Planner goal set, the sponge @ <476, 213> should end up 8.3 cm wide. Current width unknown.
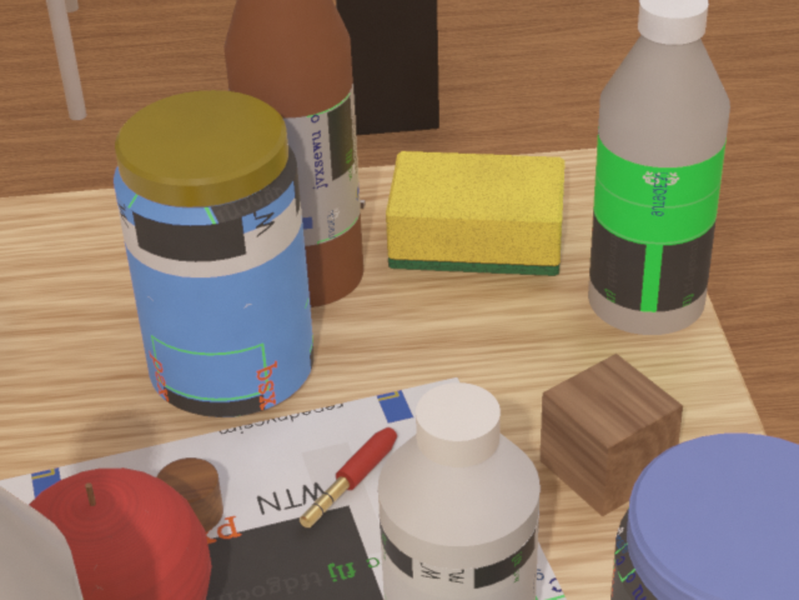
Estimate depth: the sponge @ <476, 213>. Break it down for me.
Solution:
Physical span ≈ 9.1 cm
Edges: (386, 209), (562, 216)
Apparent span = √((562 − 386)² + (216 − 209)²) = 176 px
Focal length ≈ 1490 px
Distance = focal length × physical span / apparent span = 1490 × 9.1 / 176 = 77.0 cm
